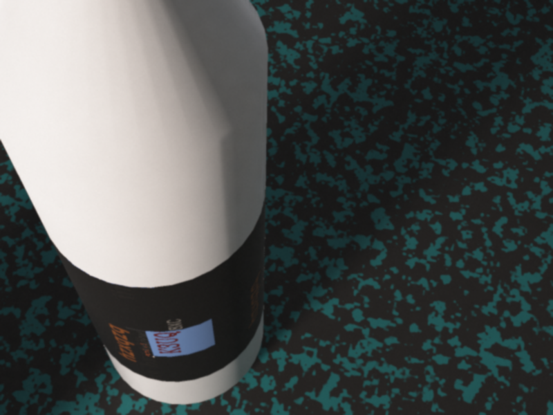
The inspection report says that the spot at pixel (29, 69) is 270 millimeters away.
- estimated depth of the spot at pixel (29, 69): 270 millimeters
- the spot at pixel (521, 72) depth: 699 millimeters
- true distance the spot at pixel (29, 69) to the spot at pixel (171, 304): 159 millimeters
